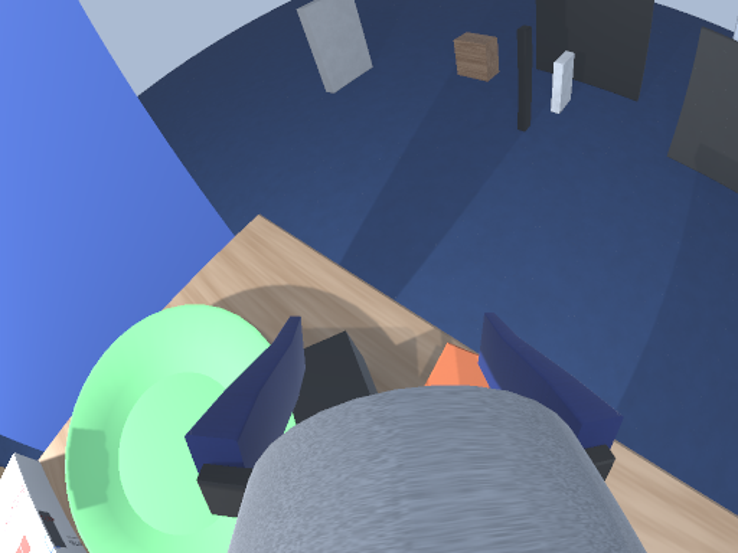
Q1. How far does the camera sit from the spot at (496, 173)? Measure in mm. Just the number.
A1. 1368

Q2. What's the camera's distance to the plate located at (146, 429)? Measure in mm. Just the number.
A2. 217

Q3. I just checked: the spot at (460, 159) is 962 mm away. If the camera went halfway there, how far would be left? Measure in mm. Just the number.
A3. 481

